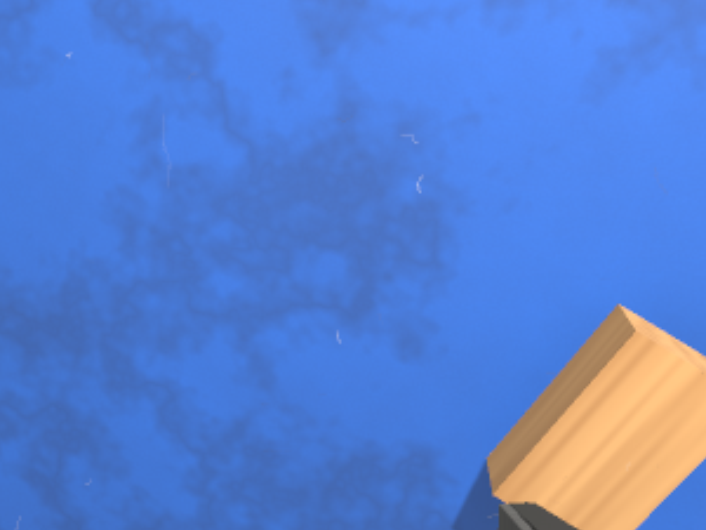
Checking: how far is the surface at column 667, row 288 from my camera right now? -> 9.3 inches
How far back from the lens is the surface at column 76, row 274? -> 9.6 inches
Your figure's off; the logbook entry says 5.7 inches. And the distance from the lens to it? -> 5.7 inches
